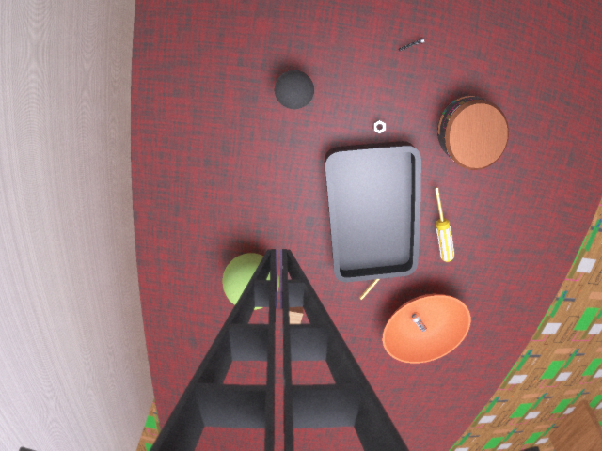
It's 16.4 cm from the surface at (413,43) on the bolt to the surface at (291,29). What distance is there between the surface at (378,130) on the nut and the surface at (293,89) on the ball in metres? 0.138m
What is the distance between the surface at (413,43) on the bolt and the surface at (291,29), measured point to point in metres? 0.164m
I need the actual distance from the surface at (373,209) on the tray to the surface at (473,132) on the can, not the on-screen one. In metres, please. 0.19m
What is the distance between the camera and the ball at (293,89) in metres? 0.449m
